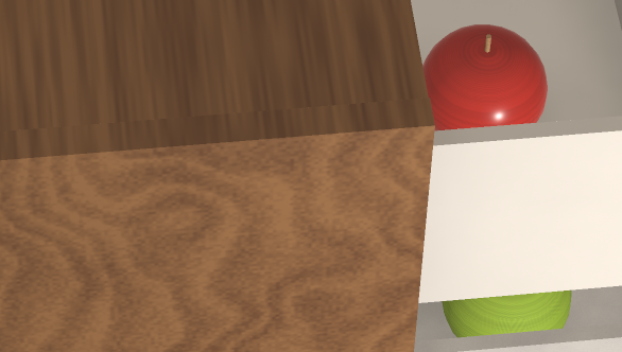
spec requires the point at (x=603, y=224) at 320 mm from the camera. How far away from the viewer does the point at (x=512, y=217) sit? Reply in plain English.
The point at (x=512, y=217) sits about 1163 mm away.
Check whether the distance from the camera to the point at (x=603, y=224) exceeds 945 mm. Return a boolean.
True
